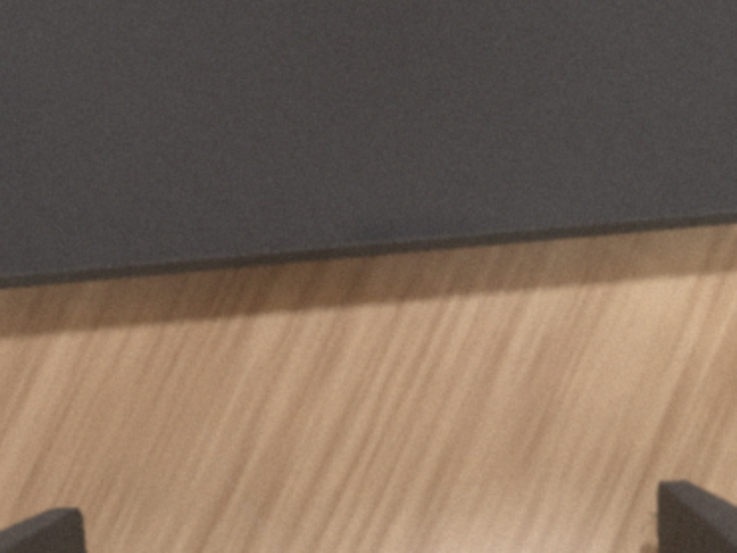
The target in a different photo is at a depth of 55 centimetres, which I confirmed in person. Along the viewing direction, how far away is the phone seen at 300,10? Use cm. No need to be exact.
Maybe 13 centimetres.

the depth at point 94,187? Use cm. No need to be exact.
13 centimetres, roughly.

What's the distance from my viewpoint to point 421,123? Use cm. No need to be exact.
About 13 centimetres.

